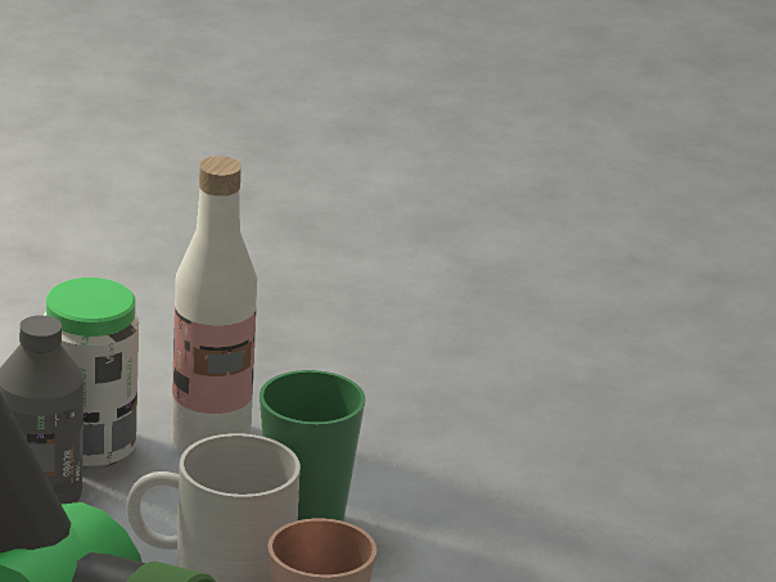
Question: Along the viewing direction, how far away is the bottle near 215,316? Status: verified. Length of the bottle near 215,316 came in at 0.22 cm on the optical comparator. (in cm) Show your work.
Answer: 0.22 cm can't be right, so I'll go by the picture.
Real size ≈ 21.7 cm
Edges: (211, 435), (220, 155)
Size in pixels = √((220 - 211)² + (435 - 155)²) = 280 px
Focal length ≈ 4300 px
Depth = focal length × real size / size in pixels = 4300 × 21.7 / 280 = 333.2 cm
